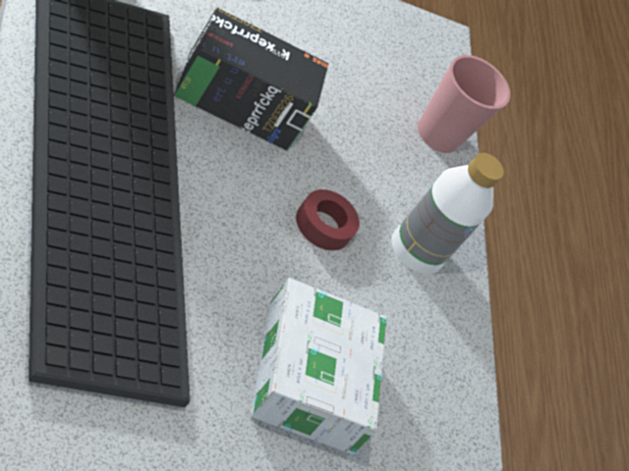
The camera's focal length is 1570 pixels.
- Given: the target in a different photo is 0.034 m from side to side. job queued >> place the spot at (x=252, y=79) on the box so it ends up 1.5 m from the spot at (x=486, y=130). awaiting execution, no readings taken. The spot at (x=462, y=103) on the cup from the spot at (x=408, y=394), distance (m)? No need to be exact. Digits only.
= 0.3
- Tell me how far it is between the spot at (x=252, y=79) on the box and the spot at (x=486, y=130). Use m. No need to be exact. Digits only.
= 1.4
